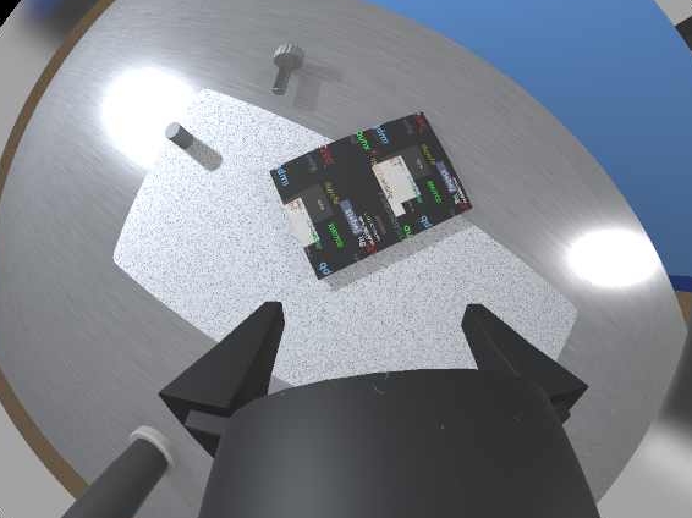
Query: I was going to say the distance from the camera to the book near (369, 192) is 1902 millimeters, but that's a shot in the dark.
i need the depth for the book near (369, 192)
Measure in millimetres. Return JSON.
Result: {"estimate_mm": 282}
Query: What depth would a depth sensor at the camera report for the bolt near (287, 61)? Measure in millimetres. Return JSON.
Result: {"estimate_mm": 266}
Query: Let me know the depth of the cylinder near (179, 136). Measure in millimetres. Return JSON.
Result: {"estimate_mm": 255}
